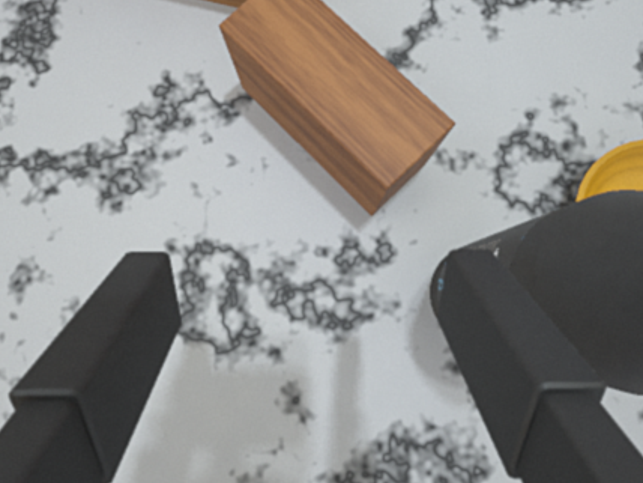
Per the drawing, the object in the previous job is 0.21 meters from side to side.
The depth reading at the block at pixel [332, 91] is 0.171 meters.
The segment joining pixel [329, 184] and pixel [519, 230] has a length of 0.111 meters.
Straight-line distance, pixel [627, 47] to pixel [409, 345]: 0.211 meters.
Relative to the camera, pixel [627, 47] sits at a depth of 0.232 meters.
